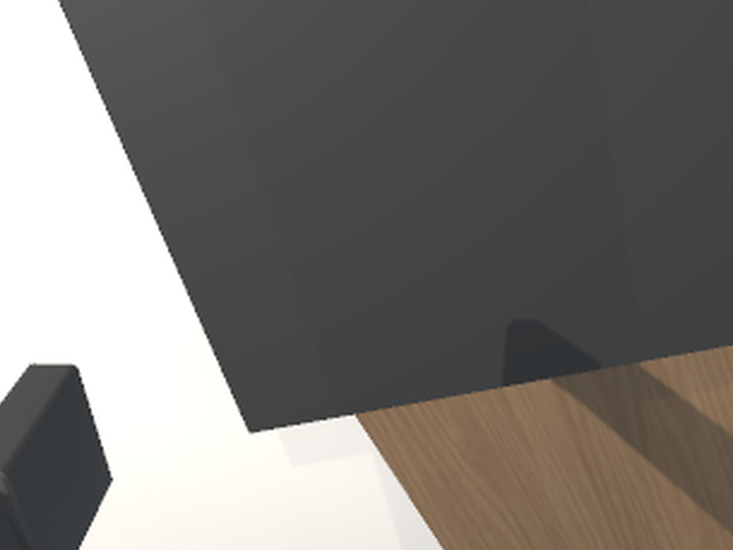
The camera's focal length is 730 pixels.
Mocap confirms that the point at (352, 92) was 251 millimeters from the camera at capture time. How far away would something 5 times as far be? 1255 millimeters
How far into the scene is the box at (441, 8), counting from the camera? roughly 235 millimeters
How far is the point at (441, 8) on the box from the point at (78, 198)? roughly 173 millimeters
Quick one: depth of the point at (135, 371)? roughly 363 millimeters
